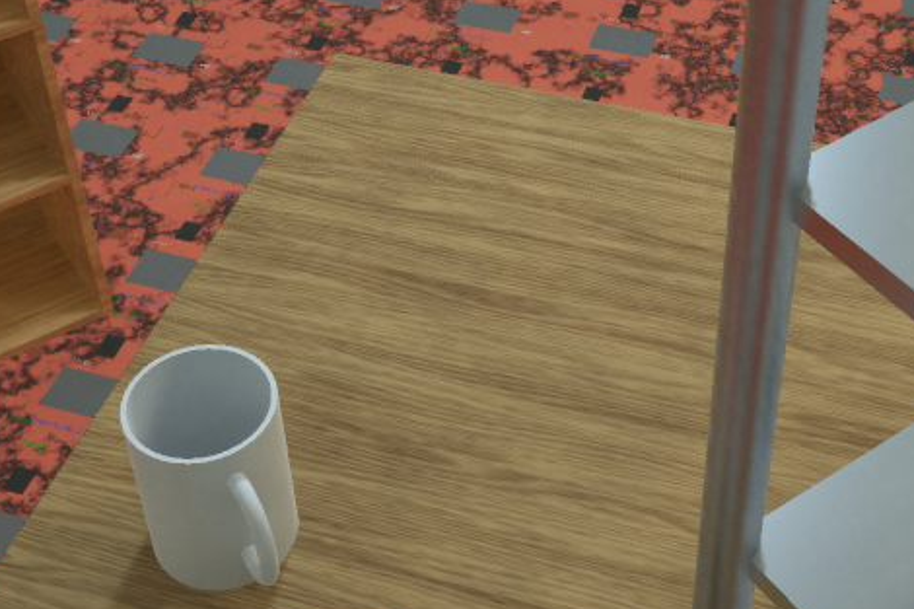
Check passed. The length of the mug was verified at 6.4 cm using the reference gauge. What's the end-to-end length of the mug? 6.4 cm
